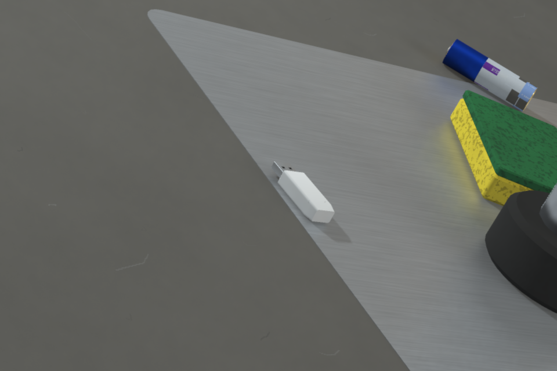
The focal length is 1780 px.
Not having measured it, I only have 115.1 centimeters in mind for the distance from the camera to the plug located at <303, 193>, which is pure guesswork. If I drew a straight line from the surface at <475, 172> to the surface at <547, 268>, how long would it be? Going straight from the surface at <475, 172> to the surface at <547, 268> covers 14.5 centimeters.
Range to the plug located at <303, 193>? The depth of the plug located at <303, 193> is 99.1 centimeters.
